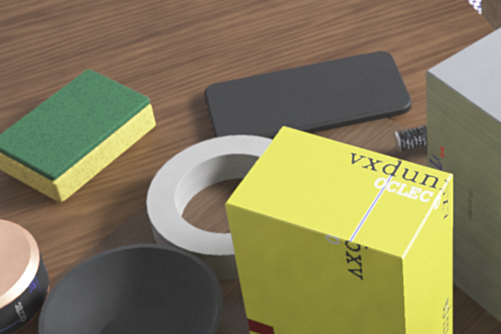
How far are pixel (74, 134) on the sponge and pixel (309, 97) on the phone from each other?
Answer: 17.3 centimetres
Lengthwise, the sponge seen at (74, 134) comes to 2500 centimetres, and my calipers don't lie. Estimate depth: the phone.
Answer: 89.4 centimetres
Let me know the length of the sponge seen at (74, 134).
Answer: I think there's been a mix-up: it looks like 10.3 centimetres, not 2500 centimetres.
